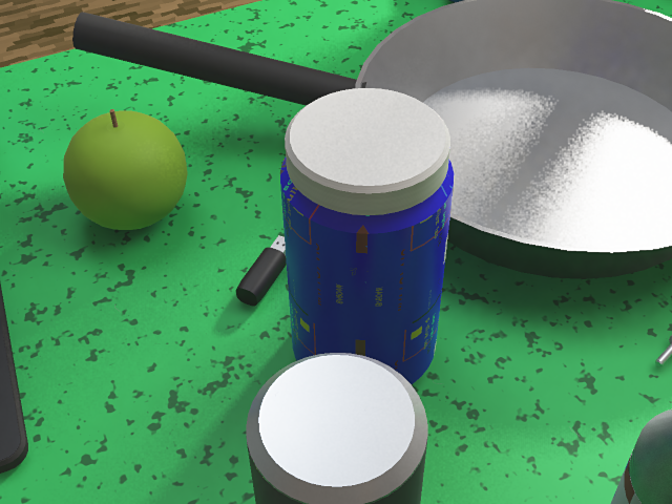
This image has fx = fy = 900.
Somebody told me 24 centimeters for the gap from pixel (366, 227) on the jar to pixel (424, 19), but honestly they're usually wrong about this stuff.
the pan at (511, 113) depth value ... 57 centimeters
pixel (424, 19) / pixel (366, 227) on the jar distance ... 28 centimeters
